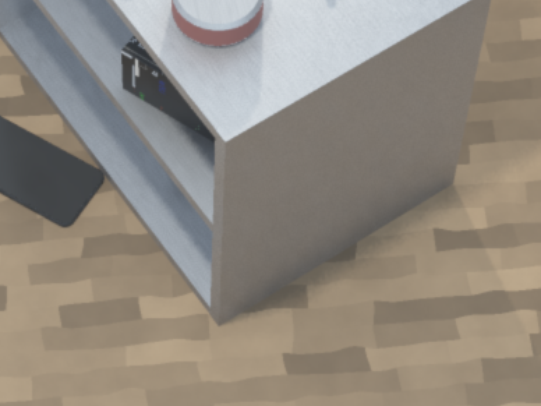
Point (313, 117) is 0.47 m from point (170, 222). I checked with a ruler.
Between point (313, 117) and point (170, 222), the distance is 0.47 m.
